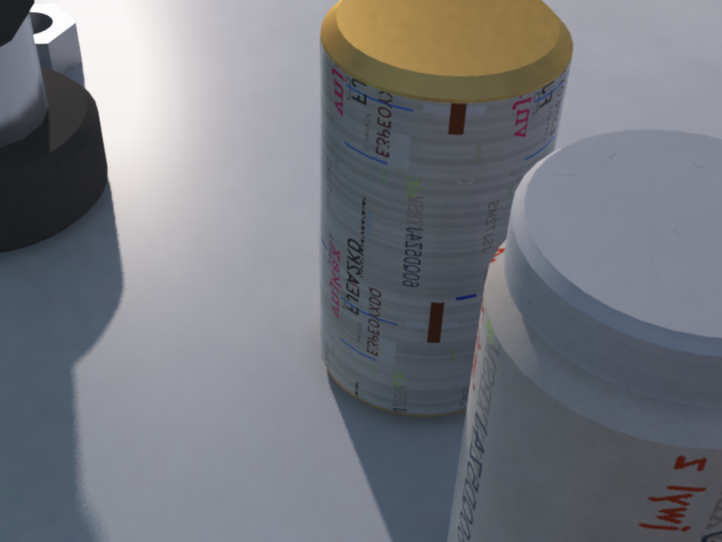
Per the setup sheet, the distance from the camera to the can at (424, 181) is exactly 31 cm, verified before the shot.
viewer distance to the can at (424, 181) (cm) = 31
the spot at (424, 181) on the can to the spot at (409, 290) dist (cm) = 4.5
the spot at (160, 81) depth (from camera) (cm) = 56.8
